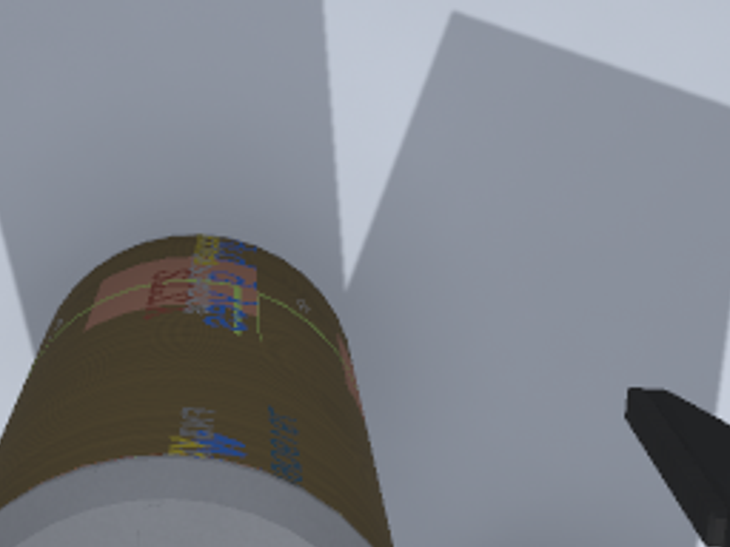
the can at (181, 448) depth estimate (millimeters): 161
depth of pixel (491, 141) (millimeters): 258
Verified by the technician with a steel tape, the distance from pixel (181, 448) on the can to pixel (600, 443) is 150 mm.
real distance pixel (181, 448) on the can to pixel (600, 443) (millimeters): 150
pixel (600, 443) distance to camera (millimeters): 283
